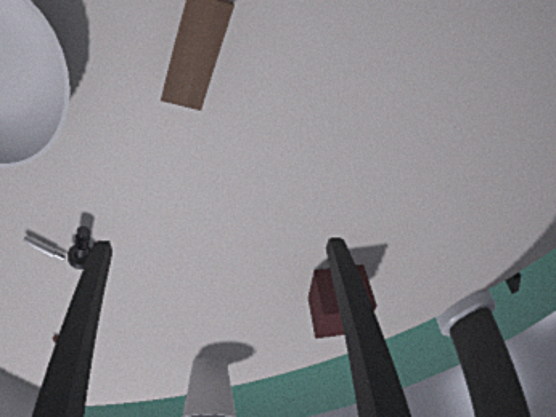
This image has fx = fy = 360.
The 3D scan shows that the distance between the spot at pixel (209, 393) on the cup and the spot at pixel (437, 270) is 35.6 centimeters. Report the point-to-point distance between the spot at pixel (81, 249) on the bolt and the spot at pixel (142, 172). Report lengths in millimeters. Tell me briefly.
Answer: I get 104 millimetres.
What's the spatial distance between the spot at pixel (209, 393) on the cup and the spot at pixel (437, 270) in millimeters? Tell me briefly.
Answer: I get 356 millimetres.
